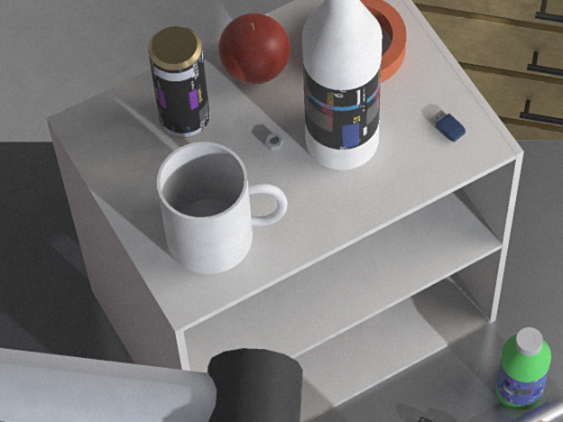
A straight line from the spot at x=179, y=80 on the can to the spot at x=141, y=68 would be 1.75 metres long.
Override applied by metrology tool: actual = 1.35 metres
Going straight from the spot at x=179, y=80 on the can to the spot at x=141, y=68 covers 1.35 metres.
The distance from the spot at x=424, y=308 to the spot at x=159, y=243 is 0.38 metres.
